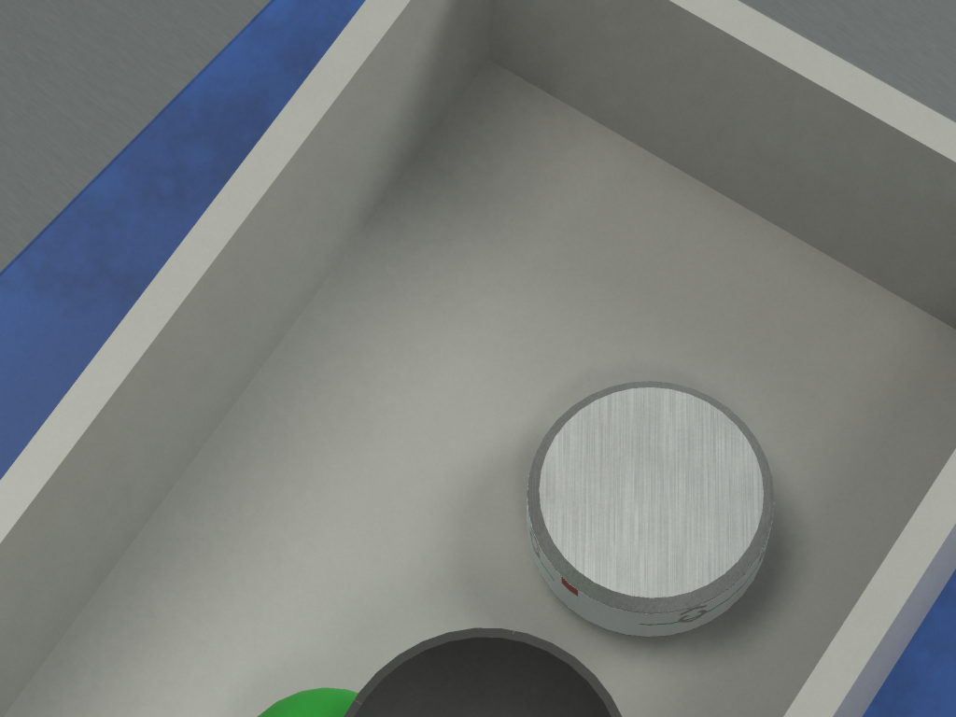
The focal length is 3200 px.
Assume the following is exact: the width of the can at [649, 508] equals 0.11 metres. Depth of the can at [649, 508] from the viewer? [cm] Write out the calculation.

True span ≈ 11.0 cm (as stated)
Edge pixels: (526, 496), (771, 521)
Apparent span = √((771 - 526)² + (521 - 496)²) = 246 px
Depth = focal length × true span / apparent span = 3200 × 11.0 / 246 = 143.1 cm
